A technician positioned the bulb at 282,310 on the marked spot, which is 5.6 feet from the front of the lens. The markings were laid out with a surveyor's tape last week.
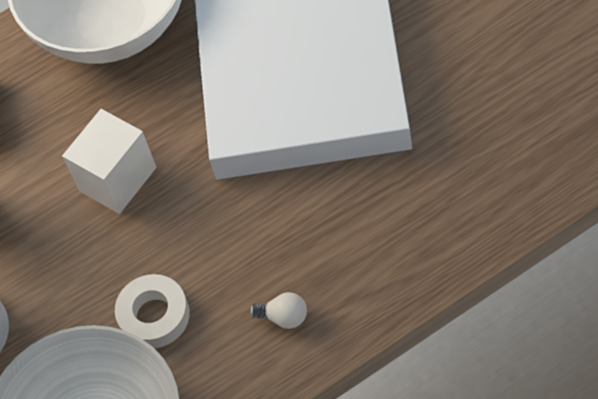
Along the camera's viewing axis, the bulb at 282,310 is 5.6 feet out.
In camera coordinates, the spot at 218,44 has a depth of 6.1 feet.
